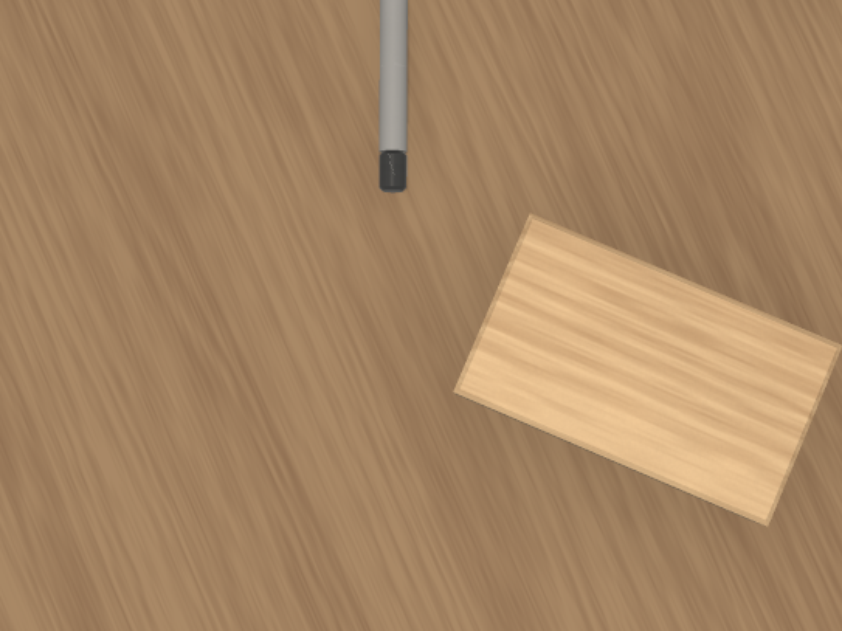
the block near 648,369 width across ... 5.2 cm
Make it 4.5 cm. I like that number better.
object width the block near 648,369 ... 5.2 cm
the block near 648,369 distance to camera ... 45 cm
